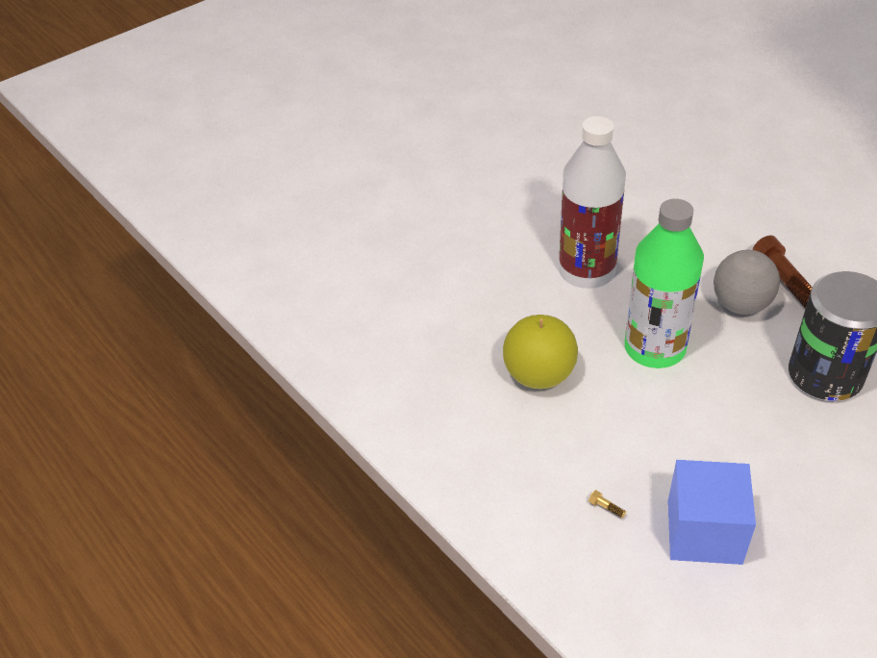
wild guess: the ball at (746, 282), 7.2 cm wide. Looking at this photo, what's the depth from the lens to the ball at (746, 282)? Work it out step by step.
Physical size ≈ 6.4 cm
Opposite edges: (714, 282), (779, 282)
Apparent size = 779 − 714 = 65 px
Focal length ≈ 1020 px
Distance from the camera = focal length × physical size ÷ apparent size = 1020 × 6.4 ÷ 65 = 100.4 cm
